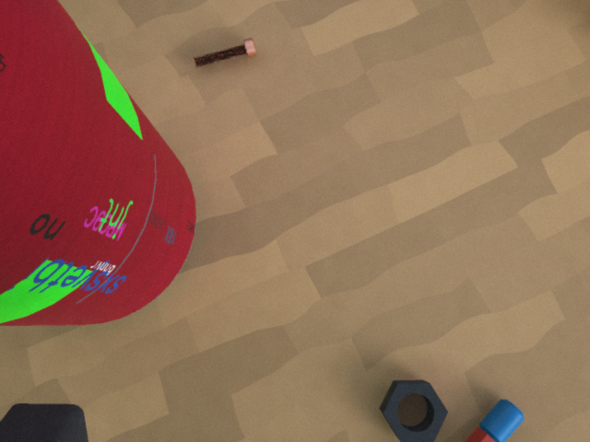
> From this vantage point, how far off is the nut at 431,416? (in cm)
About 14.7 cm
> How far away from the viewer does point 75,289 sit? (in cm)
About 10.3 cm
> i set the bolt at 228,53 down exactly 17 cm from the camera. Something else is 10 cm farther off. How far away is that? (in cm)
27 cm
